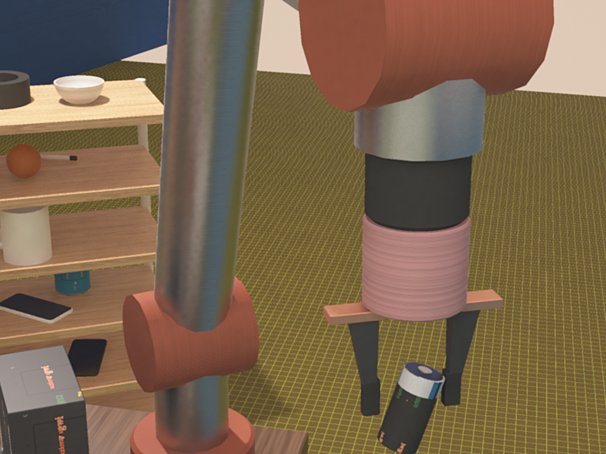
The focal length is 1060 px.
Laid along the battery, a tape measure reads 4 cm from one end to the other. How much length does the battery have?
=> 4 cm
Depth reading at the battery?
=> 45.4 cm
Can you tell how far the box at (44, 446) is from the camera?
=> 61.9 cm
